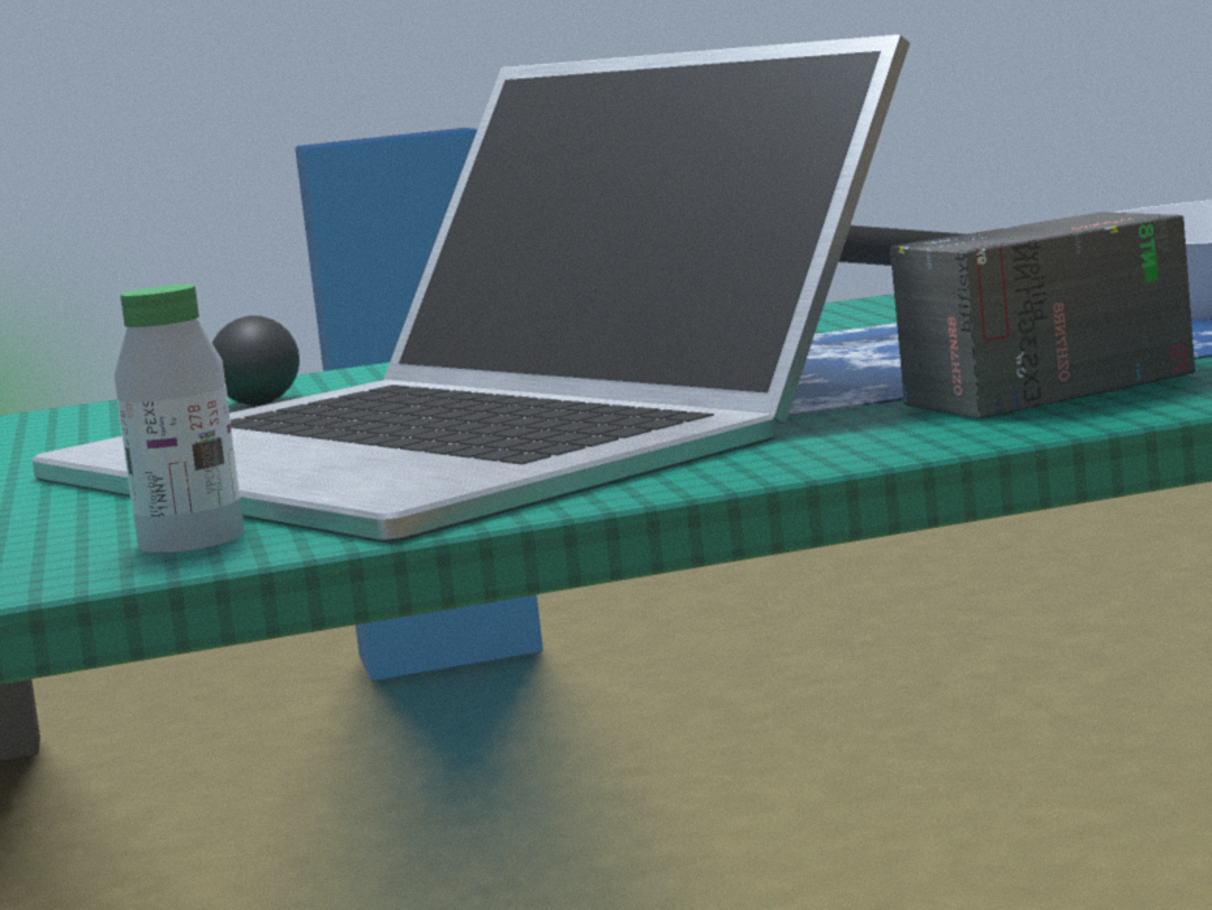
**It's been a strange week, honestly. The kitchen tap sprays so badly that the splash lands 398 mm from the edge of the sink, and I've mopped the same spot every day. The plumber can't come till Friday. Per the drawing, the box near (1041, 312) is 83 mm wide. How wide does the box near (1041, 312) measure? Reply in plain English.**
Using the given value, 83 mm.

